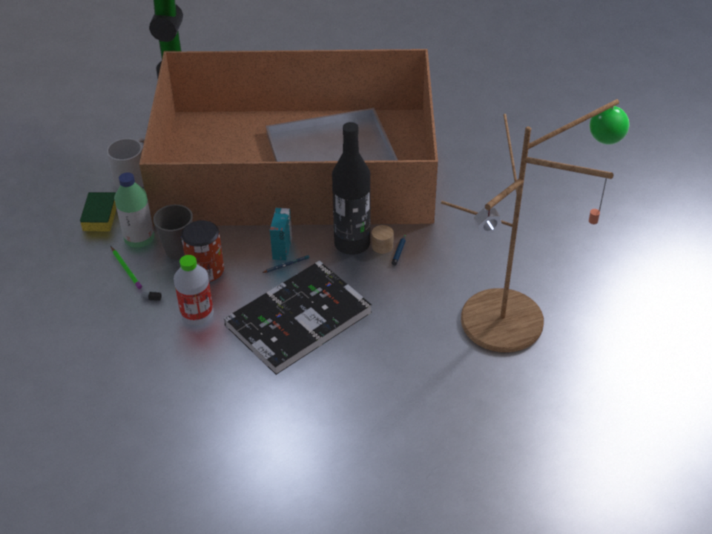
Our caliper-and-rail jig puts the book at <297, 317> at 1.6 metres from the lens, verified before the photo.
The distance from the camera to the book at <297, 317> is 1.6 metres.
